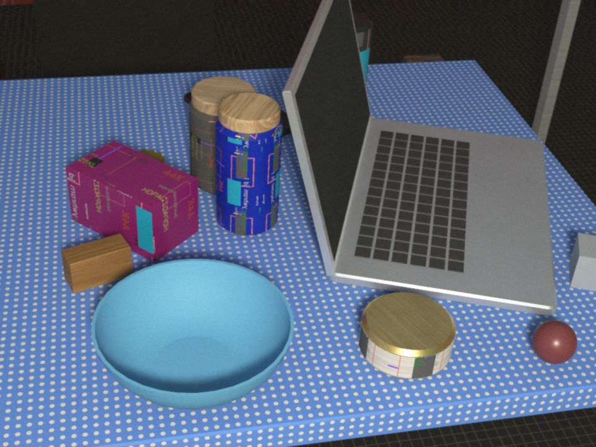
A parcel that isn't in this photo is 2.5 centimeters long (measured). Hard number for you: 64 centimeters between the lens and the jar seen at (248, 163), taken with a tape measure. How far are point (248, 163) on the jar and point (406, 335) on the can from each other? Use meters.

0.174

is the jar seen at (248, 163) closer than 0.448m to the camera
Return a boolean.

False

